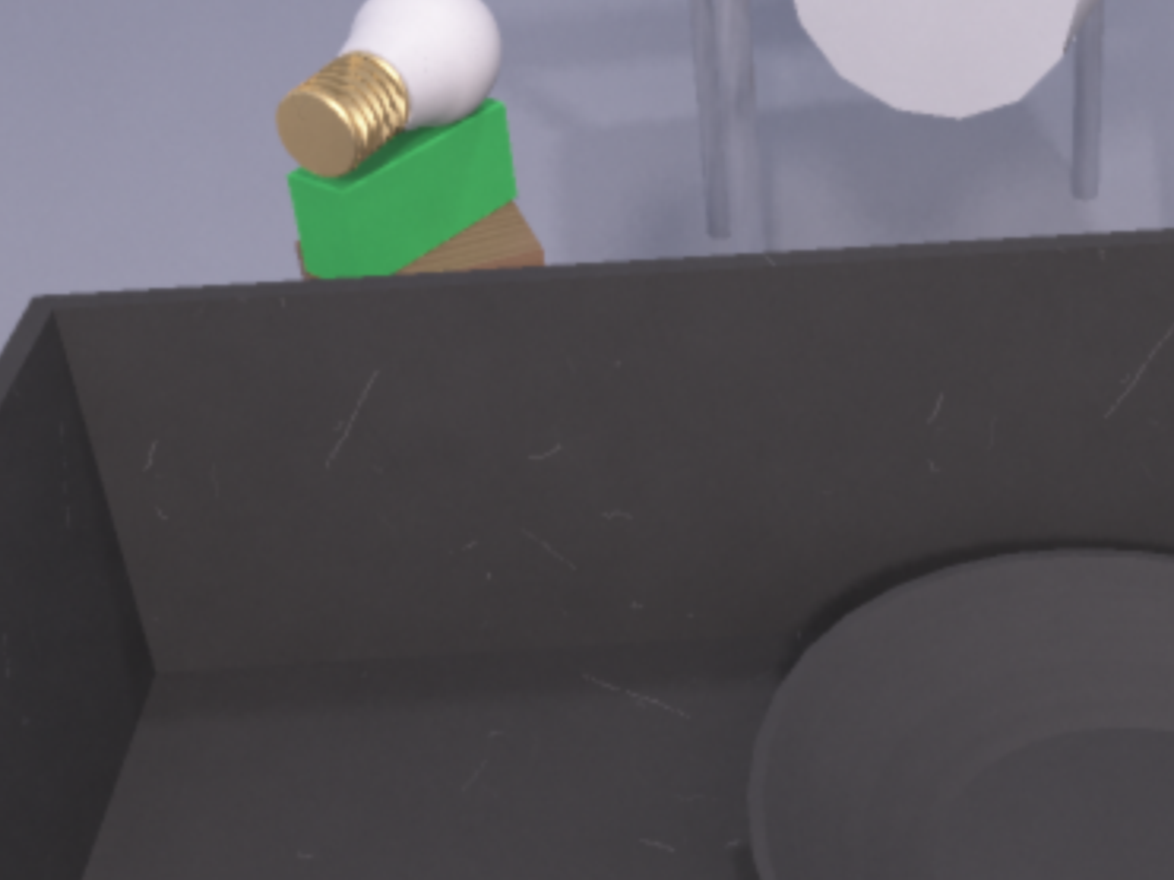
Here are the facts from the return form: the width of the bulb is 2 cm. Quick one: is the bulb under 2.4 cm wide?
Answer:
Yep.
